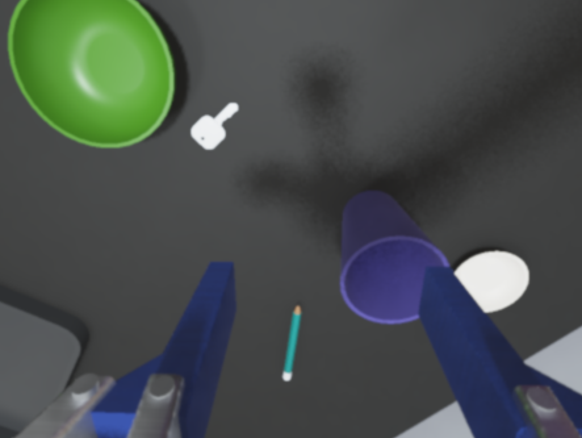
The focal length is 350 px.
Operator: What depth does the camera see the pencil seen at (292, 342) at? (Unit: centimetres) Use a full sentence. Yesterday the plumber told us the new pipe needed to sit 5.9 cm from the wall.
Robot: The range from the camera to the pencil seen at (292, 342) is 44.3 cm.
